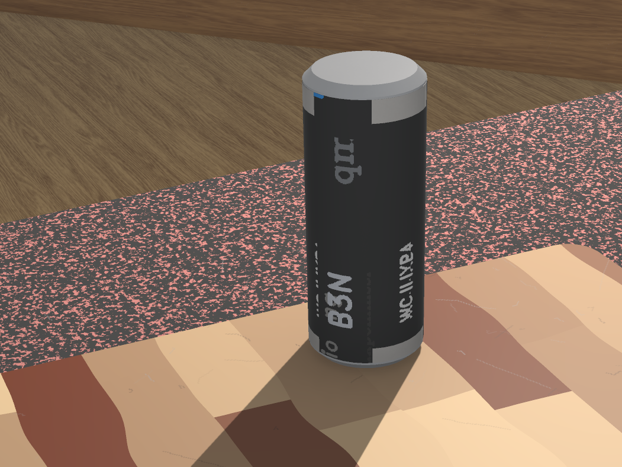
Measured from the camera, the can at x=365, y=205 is 59.6 centimetres away.
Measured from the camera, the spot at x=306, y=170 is 61 centimetres away.
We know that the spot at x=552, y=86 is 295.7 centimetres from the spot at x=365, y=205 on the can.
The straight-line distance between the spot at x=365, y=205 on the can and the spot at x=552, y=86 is 295.7 centimetres.
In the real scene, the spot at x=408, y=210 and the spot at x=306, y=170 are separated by 4.3 centimetres, point to point.
